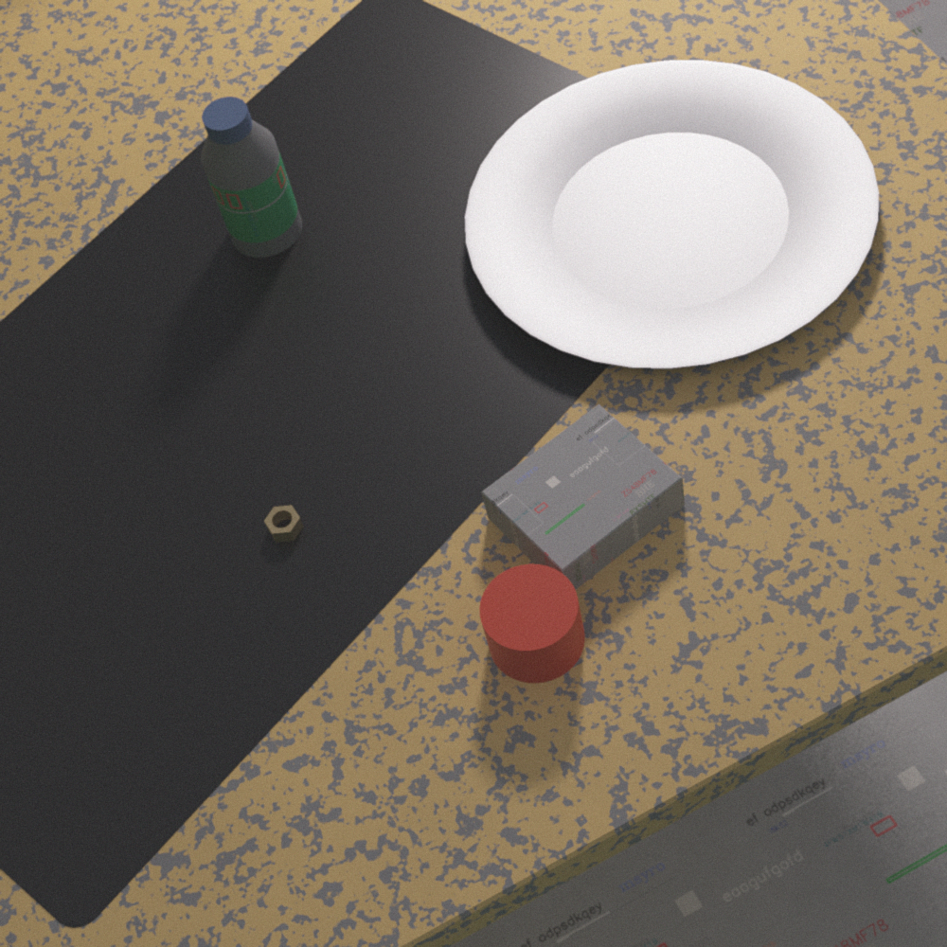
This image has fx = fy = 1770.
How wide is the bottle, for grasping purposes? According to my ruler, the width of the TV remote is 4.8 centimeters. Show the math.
Distance from the camera ≈ 115.9 cm
Edges: (212, 189), (282, 163)
Apparent span = √((282 − 212)² + (189 − 163)²) = 75 px
Real span = distance from the camera × apparent span / focal length = 115.9 × 75 / 1770 = 4.9 cm
